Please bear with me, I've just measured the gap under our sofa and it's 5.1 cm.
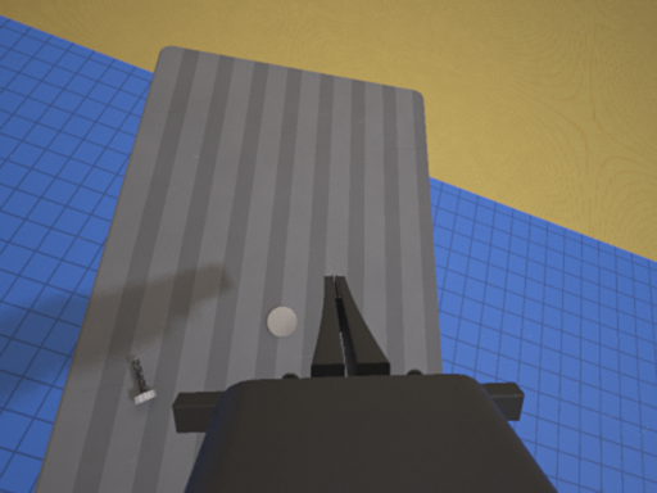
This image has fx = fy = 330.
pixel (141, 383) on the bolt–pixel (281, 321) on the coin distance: 9.6 cm
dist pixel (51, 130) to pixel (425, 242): 31.9 cm
